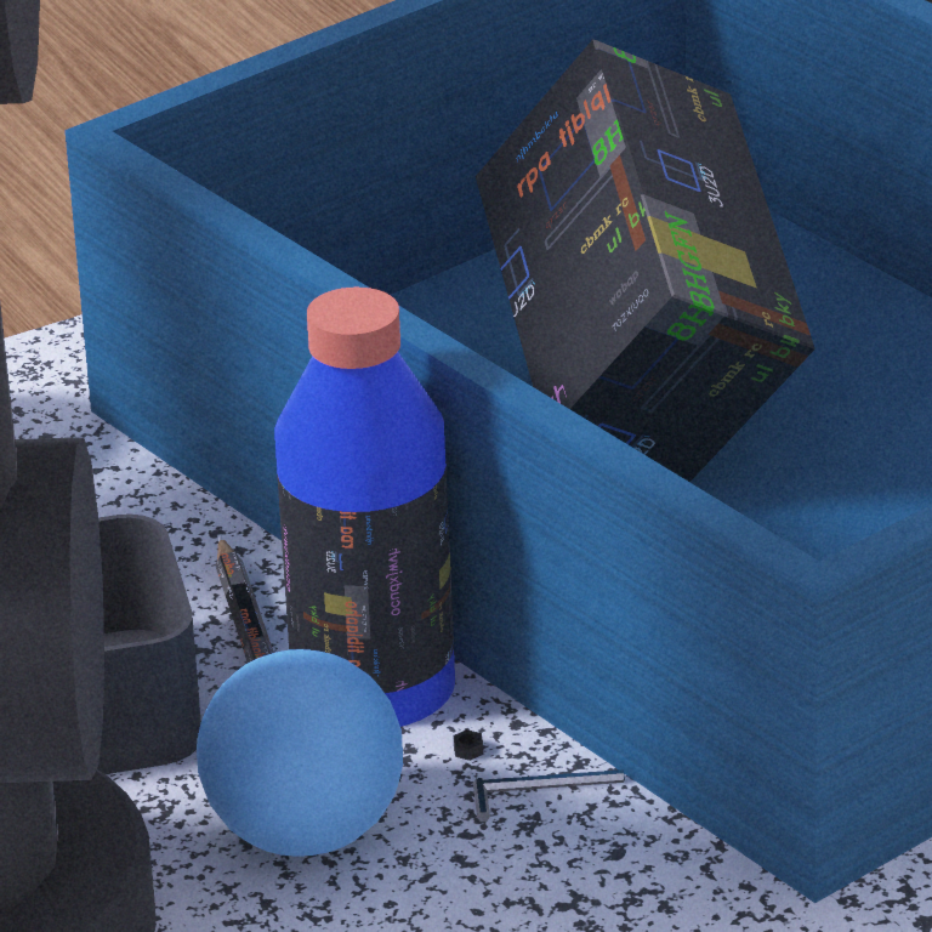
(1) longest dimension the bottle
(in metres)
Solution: about 0.13 m
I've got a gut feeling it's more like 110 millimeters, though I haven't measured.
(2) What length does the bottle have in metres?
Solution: about 0.13 m
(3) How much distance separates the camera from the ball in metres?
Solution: about 1.45 m
